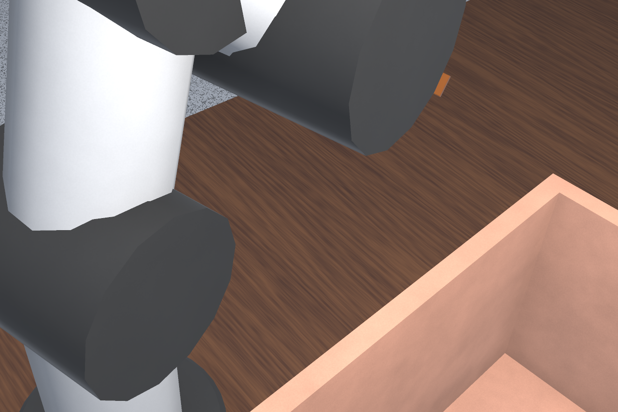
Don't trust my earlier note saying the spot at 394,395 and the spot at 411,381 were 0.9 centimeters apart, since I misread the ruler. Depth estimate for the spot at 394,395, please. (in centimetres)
48.9
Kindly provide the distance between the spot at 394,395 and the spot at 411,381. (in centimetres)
1.6
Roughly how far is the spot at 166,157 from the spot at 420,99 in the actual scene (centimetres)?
13.2
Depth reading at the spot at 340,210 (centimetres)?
74.4
